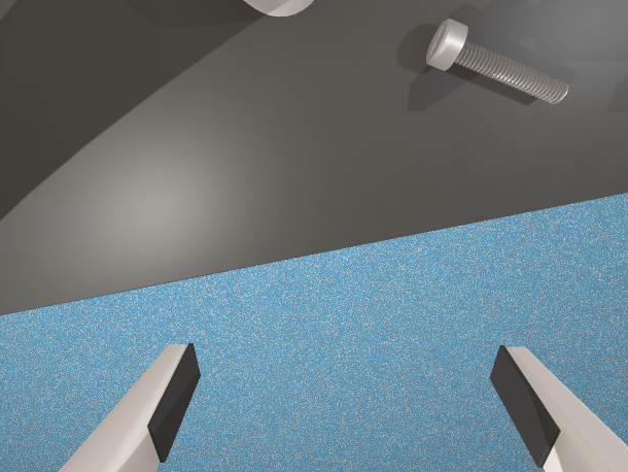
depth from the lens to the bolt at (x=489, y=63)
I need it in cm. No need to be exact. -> 17 cm
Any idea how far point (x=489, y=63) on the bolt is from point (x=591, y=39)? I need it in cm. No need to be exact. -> 6 cm
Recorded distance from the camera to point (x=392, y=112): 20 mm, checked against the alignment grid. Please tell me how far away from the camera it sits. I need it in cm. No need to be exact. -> It looks closer to 20 cm, so I'd double-check that 20 mm.
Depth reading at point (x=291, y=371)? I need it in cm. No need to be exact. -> 121 cm
